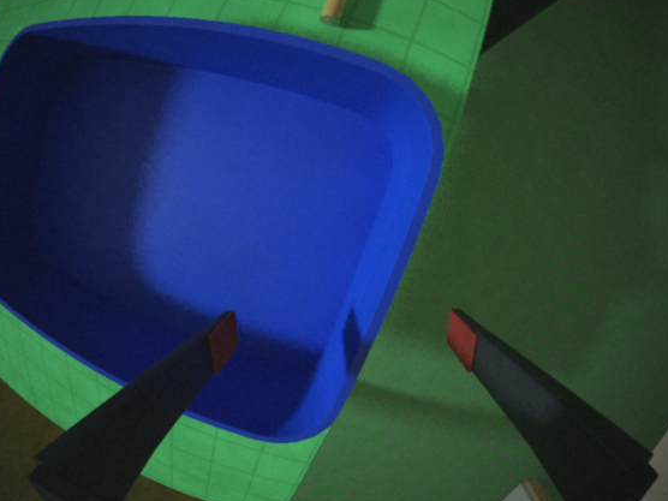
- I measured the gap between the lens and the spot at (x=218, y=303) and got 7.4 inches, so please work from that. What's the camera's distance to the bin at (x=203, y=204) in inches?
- 6.9 inches
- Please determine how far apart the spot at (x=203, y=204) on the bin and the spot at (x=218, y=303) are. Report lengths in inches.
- 2.5 inches
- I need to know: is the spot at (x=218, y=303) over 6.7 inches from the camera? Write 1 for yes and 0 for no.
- 1
